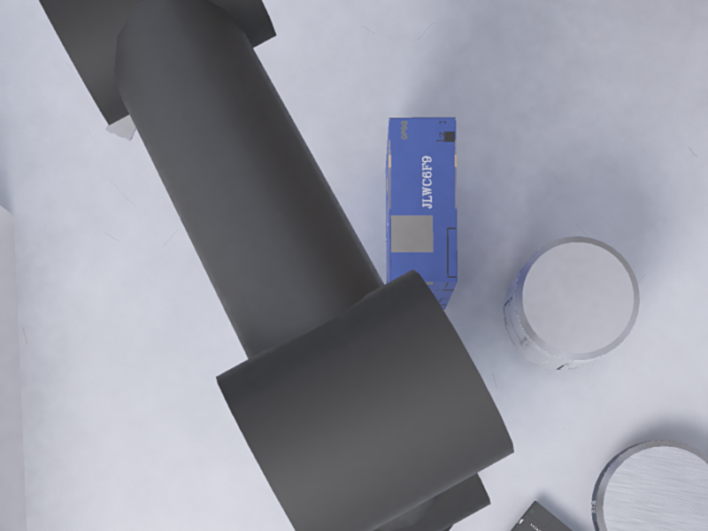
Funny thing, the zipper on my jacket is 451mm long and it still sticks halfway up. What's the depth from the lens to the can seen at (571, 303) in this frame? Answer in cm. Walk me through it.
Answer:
Actual size ≈ 7.3 cm
Edge pixels: (538, 250), (601, 355)
Size in the image = sqrt((601 - 538)^2 + (355 - 250)^2) = 122 px
Focal length ≈ 1990 px
Depth = focal length * actual size / size in the image = 1990 * 7.3 / 122 = 119.1 cm
